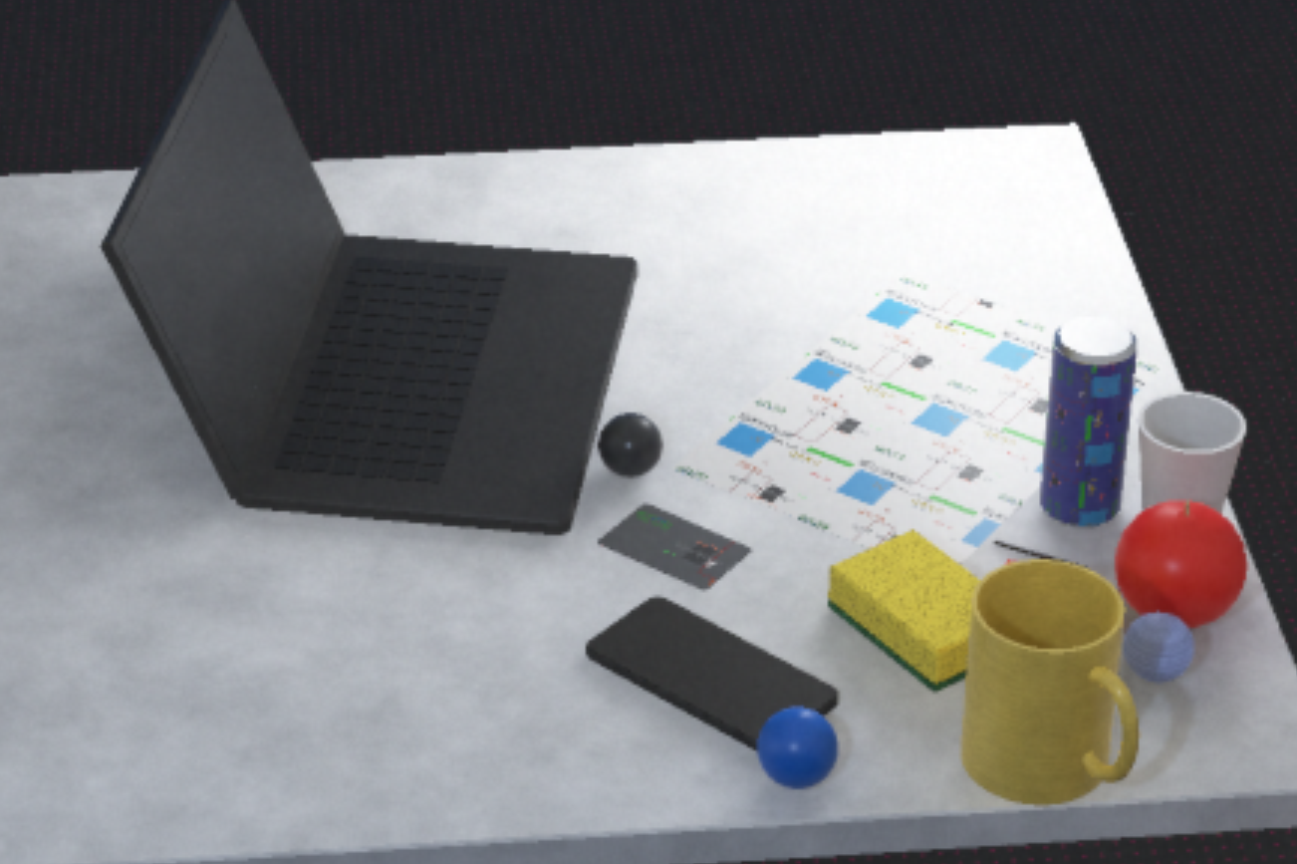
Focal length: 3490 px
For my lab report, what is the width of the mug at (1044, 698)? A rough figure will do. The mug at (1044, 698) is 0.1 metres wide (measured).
0.1 metres
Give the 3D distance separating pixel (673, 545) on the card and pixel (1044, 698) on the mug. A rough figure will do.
0.4 metres
